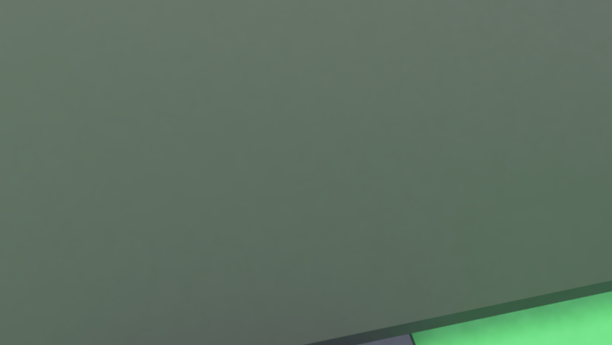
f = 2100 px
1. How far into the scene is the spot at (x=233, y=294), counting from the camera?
96.8 cm
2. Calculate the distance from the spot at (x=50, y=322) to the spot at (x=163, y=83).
15.9 cm
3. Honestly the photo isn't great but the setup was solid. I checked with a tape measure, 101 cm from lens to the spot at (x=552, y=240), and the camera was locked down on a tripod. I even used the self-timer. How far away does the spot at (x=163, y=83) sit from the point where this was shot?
83.7 cm
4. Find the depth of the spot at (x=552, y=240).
101 cm
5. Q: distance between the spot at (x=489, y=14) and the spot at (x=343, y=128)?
8.1 cm
